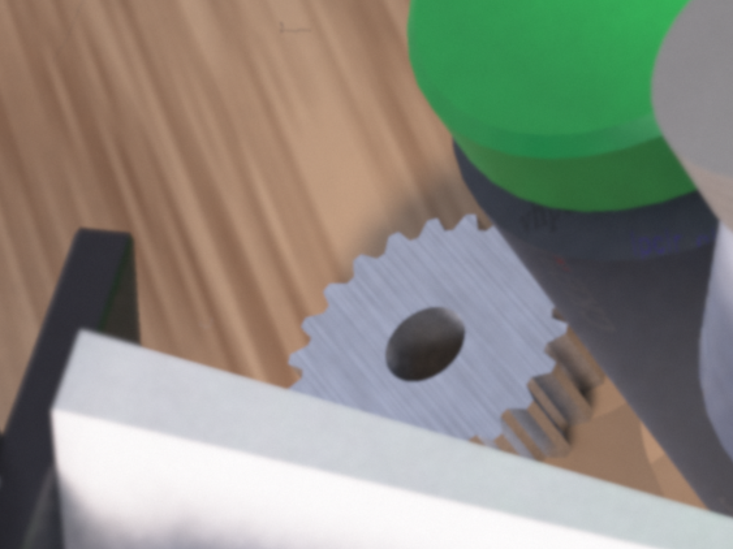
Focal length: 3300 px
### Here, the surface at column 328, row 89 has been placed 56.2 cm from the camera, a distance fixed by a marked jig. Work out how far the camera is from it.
56.2 cm

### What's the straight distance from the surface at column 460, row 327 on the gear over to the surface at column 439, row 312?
0.4 cm

